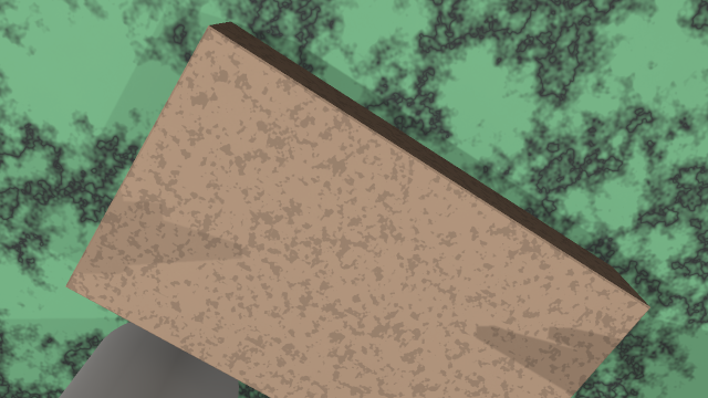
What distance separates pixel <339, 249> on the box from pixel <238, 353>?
About 6.3 centimetres, straight-line.

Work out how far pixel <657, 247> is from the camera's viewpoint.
28.9 centimetres, roughly.

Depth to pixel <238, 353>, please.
About 26.1 centimetres from the camera.

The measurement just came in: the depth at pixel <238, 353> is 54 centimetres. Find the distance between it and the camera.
That's 54 centimetres.

